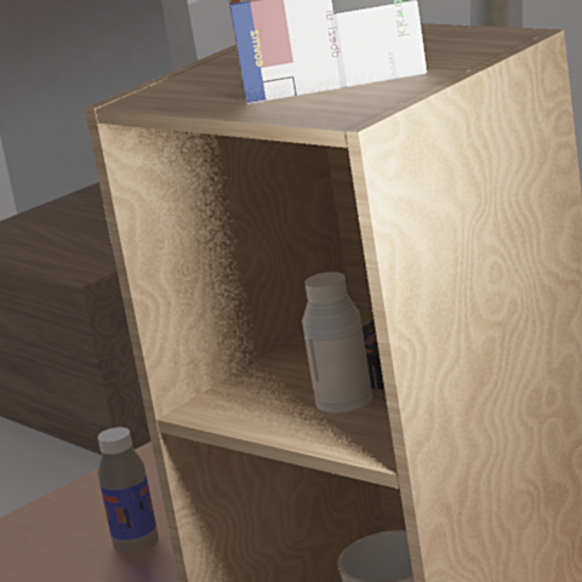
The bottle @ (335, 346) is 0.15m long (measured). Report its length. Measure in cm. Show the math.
Actual size ≈ 15.0 cm (as stated)
No estimate is needed, so the answer is 15.0 cm.
